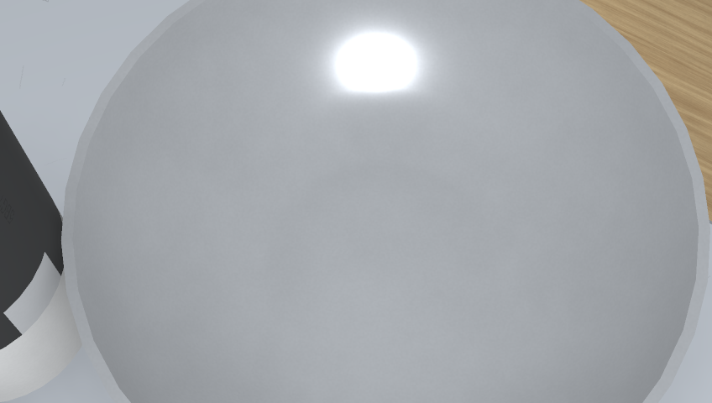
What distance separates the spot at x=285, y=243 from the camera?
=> 371mm
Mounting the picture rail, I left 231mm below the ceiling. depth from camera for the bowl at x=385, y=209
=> 375mm
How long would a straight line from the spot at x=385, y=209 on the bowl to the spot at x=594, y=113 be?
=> 68mm
